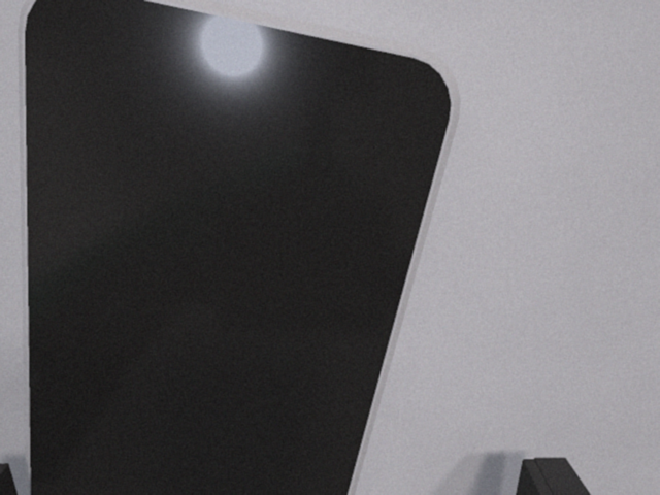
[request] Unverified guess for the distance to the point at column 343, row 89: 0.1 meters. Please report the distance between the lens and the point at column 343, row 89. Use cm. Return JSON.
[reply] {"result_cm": 8.2}
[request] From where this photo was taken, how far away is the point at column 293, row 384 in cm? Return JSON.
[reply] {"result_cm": 10.2}
